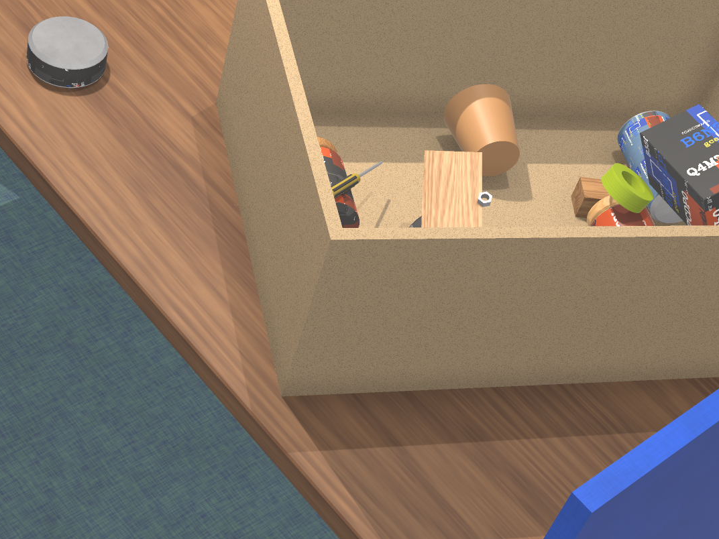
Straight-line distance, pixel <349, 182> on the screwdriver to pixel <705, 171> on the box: 1.2 ft.
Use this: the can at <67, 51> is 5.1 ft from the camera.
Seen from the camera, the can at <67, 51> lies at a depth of 5.1 ft.
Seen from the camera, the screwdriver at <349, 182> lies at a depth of 4.8 ft.
